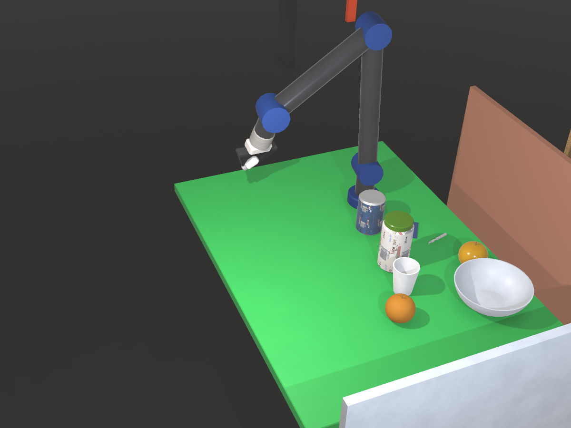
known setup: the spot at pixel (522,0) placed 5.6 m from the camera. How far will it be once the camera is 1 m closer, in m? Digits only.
4.6

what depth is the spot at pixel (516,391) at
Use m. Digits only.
1.5

